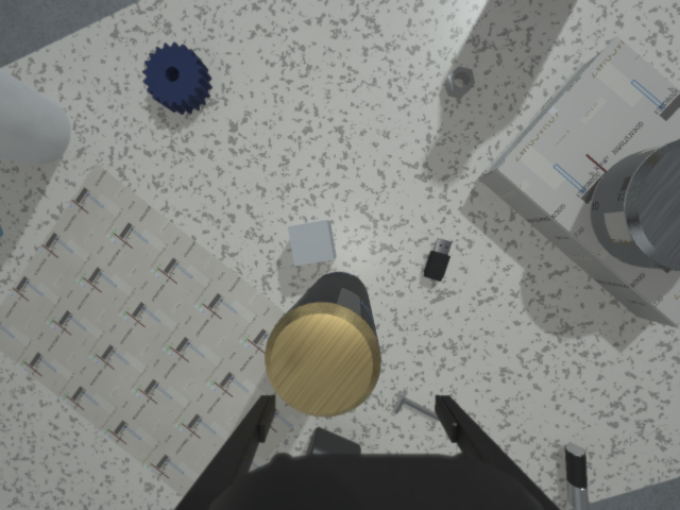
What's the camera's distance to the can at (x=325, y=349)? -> ~12.2 cm
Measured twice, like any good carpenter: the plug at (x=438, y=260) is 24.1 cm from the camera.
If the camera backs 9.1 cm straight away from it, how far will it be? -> 33.2 cm
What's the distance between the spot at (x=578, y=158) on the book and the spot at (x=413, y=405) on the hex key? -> ~23.9 cm
